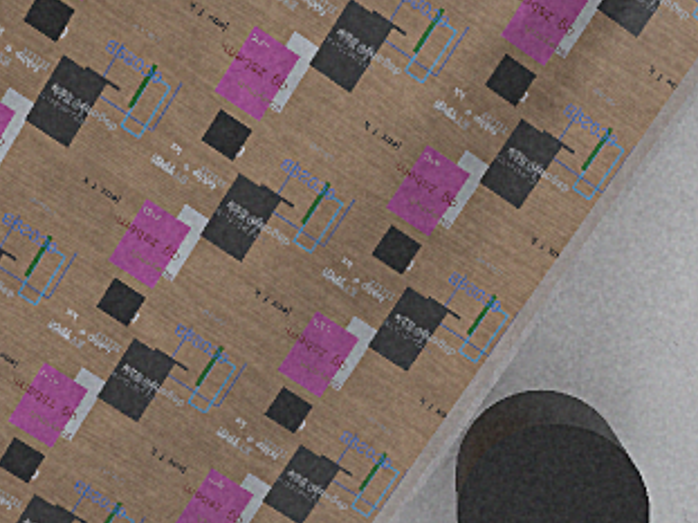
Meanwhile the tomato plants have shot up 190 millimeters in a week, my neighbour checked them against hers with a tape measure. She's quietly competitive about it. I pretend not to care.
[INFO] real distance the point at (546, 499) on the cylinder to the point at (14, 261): 1164 millimeters.
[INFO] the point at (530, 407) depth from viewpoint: 234 millimeters.
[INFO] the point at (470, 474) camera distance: 220 millimeters.
